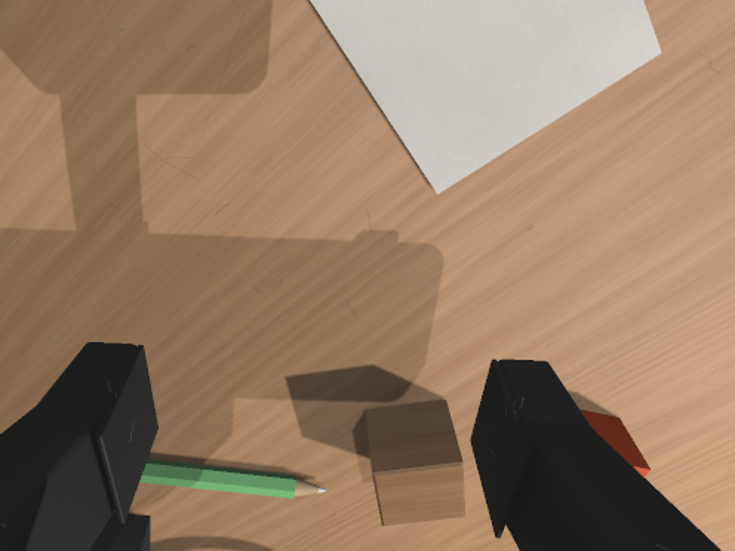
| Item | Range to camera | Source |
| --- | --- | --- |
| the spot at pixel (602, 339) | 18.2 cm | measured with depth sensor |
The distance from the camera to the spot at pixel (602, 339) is 18.2 cm.
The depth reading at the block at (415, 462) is 16.9 cm.
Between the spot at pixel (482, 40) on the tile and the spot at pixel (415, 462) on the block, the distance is 11.7 cm.
